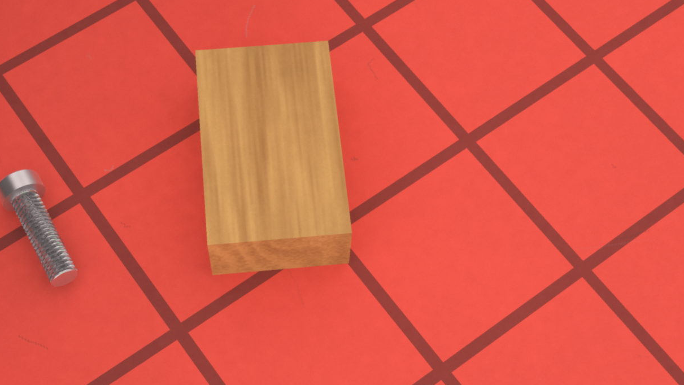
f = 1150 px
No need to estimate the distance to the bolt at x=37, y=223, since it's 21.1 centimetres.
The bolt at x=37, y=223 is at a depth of 21.1 centimetres.
